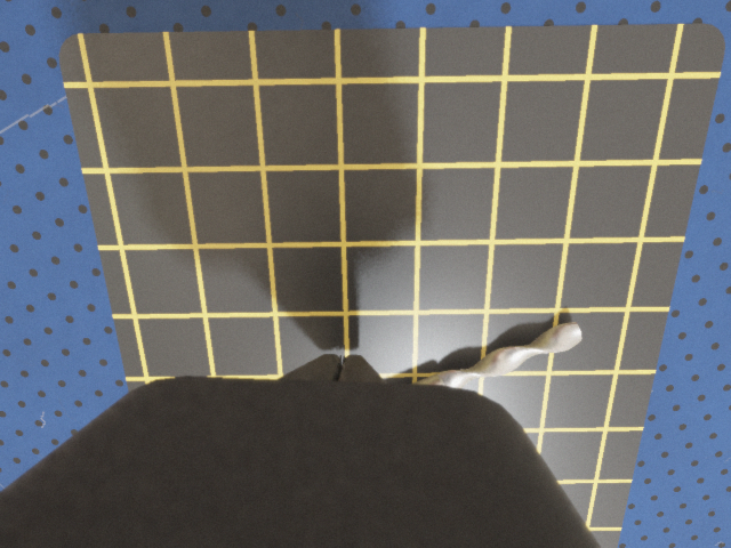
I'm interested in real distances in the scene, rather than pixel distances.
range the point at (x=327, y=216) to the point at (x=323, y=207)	0.3 cm
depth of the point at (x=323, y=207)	13.2 cm
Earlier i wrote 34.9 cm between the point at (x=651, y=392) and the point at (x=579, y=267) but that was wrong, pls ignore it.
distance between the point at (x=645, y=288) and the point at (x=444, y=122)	9.6 cm
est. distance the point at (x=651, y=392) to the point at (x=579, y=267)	6.4 cm
